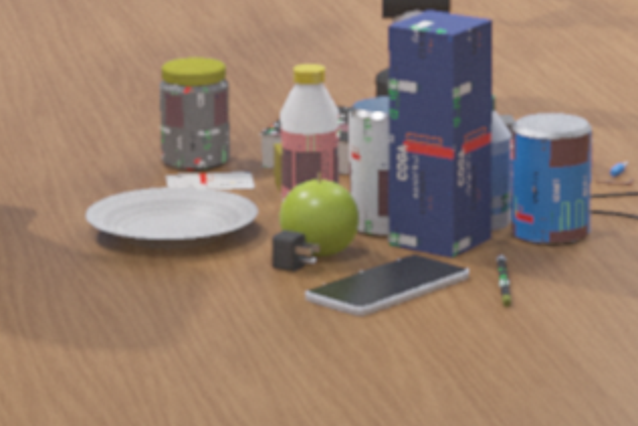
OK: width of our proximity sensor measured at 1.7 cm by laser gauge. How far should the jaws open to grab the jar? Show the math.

Distance: about 295.2 cm
Edges: (160, 115), (229, 115)
Size in pixels = 229 - 160 = 69 px
Focal length: about 2890 px
Physical size = distance * size in pixels / focal length = 295.2 * 69 / 2890 = 7.0 cm
